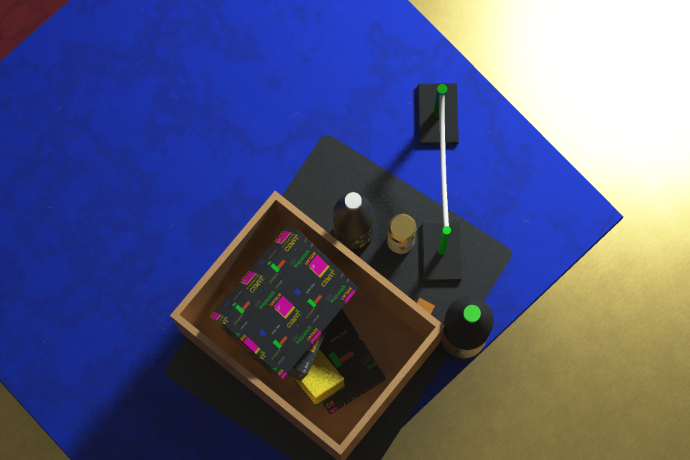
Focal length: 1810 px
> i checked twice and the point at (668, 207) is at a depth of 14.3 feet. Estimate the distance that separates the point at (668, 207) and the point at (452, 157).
Straight line: 3.2 feet.
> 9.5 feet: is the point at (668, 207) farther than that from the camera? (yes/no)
yes
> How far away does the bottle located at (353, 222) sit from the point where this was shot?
It's 10.9 feet away.
